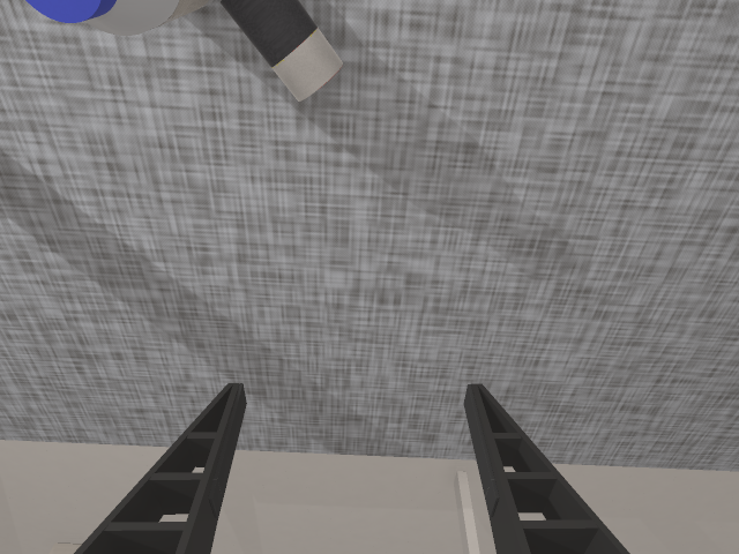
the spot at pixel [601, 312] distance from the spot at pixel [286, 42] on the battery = 0.313 m.
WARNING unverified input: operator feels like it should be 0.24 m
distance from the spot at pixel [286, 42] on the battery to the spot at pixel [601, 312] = 0.313 m.
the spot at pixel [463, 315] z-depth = 0.391 m.
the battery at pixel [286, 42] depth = 0.241 m.
